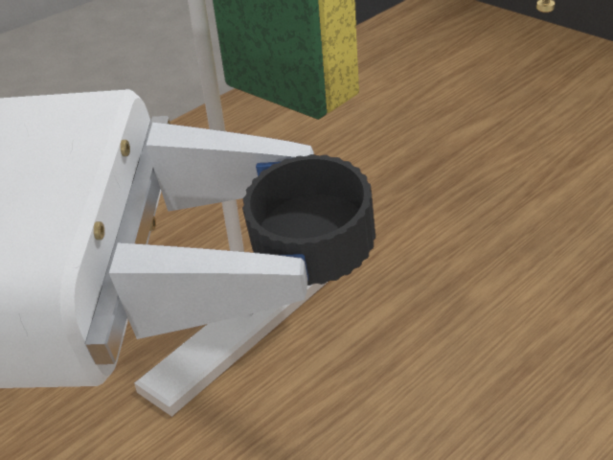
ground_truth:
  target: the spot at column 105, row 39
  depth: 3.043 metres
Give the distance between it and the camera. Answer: 3.043 metres
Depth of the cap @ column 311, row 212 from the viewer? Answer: 0.318 metres
